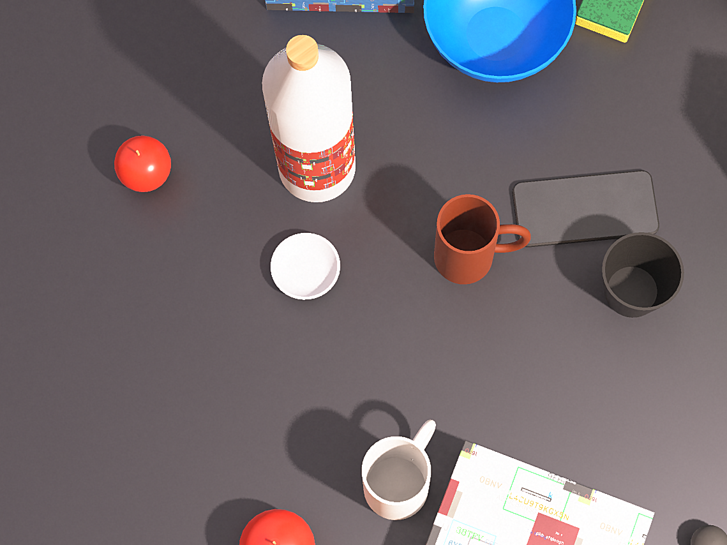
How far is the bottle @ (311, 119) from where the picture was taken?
1.5 m

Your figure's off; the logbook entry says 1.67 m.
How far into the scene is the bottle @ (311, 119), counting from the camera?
1.67 m

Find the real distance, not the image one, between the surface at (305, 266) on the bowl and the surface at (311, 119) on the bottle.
0.28 m

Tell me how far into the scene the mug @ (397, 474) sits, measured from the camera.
1.82 m

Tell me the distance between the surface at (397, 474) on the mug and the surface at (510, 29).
0.6 m

